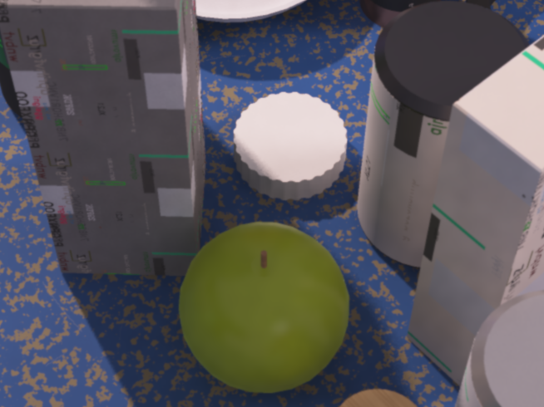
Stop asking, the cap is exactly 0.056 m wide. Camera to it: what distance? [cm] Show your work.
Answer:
True size = 5.6 cm (your figure)
Edges: (234, 146), (346, 146)
Apparent size = 346 - 234 = 112 px
Focal length ≈ 1230 px
Depth = focal length * true size / apparent size = 1230 * 5.6 / 112 = 61.5 cm
